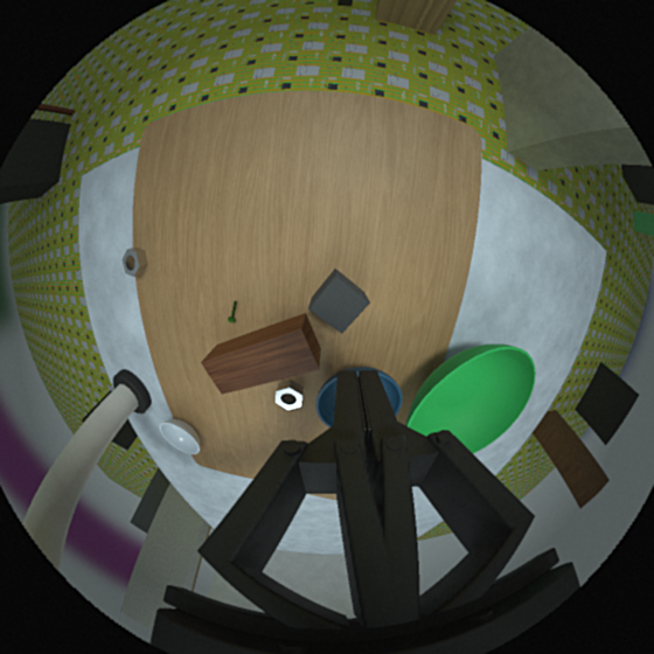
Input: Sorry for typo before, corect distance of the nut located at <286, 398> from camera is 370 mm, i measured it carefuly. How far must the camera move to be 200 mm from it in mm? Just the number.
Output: 170
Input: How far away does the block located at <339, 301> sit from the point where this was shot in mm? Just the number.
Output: 256
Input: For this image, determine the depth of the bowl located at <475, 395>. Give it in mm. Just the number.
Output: 371
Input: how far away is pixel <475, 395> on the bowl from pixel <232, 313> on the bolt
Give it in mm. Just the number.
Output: 468
